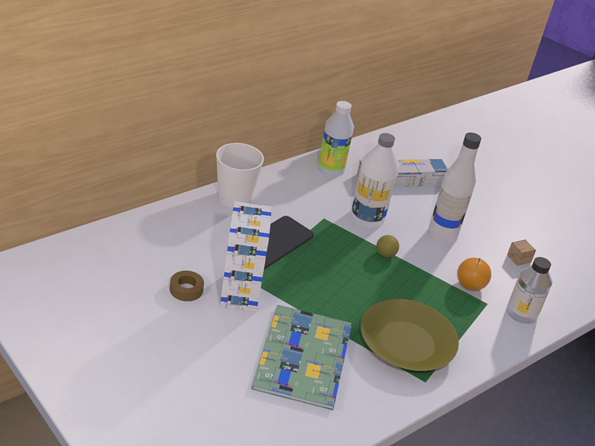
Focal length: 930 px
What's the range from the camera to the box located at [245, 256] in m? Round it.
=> 1.5 metres
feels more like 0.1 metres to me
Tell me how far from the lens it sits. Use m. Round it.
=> 1.5 metres
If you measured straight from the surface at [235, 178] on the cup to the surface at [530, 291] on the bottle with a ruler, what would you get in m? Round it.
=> 0.6 metres
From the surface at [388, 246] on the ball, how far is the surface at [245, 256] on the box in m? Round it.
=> 0.3 metres
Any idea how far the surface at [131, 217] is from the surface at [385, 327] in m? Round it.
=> 0.5 metres
